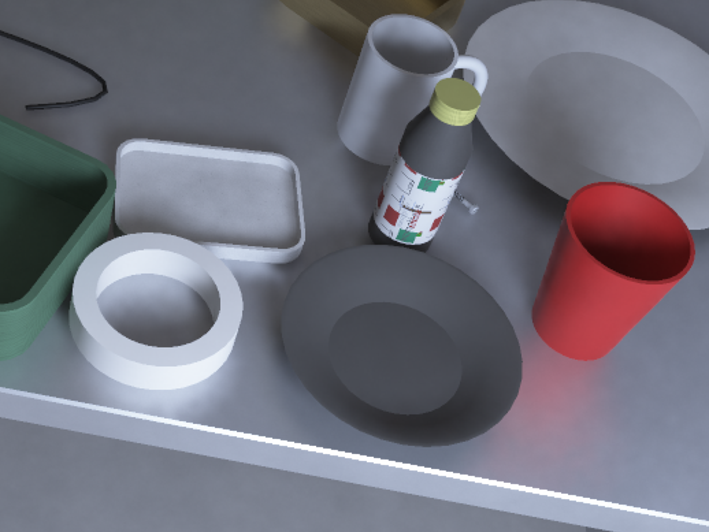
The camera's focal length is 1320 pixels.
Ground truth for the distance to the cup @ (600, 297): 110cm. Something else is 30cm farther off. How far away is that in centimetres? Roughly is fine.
140
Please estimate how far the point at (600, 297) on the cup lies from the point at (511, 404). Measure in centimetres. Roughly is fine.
12
